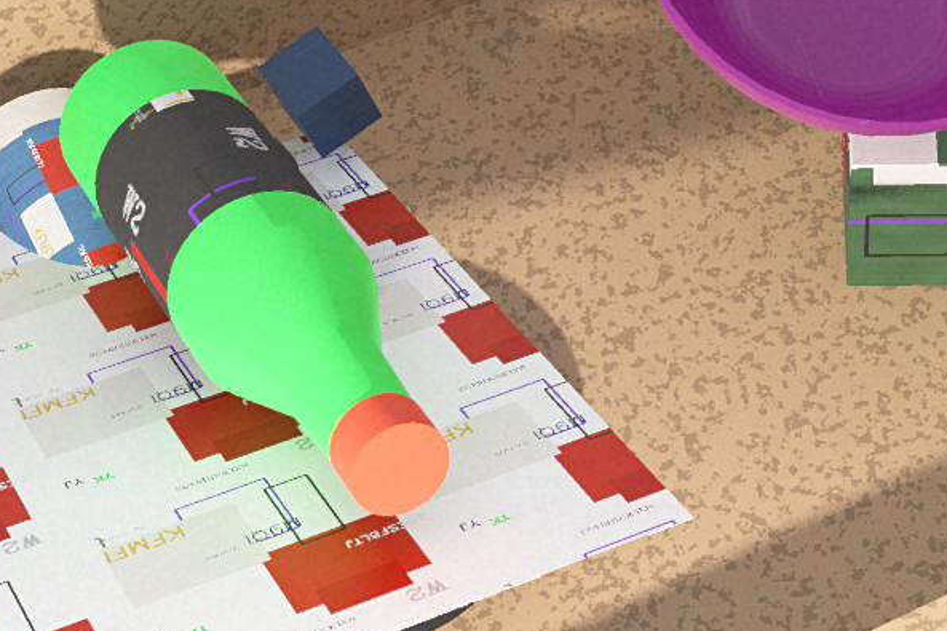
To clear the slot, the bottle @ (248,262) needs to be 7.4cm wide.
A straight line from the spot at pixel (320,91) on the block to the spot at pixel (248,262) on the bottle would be 17.3cm long.
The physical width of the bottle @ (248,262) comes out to 5.8cm.
